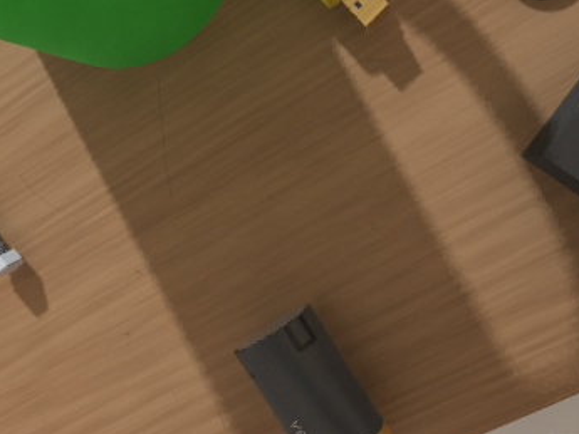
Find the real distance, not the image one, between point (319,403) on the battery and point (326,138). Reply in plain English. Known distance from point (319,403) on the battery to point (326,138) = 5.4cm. It comes to 5.4cm.
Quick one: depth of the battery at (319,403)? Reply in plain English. 12.1cm from the camera.
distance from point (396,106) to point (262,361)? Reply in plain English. I get 5.8cm.
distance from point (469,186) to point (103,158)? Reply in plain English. It comes to 8cm.
